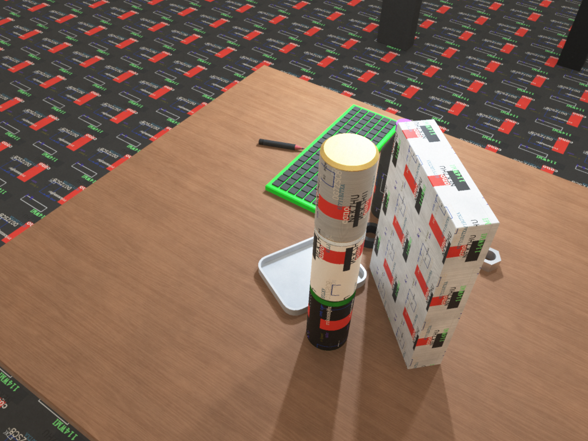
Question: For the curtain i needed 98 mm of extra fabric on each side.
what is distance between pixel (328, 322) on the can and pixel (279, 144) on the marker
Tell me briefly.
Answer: Straight line: 514 mm.

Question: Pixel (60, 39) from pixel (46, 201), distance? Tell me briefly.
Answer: 1344 mm or so.

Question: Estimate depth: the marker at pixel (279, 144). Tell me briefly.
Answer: 1191 mm or so.

